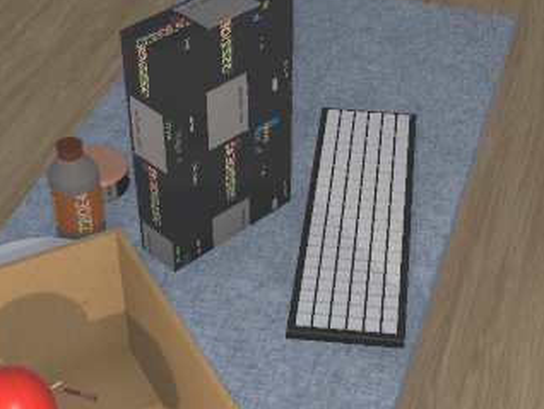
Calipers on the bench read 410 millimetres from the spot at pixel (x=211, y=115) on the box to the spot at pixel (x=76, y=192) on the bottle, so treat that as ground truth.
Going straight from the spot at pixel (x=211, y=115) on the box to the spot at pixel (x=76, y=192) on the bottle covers 410 millimetres.
